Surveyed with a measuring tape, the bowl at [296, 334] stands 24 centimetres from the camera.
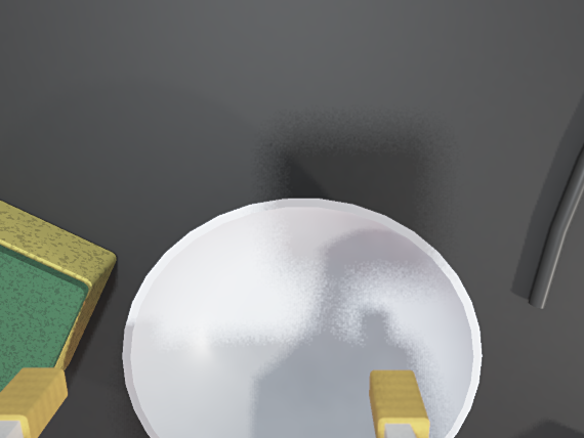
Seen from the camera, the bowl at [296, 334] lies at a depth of 24 centimetres.
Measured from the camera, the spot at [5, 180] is 22.4 centimetres away.
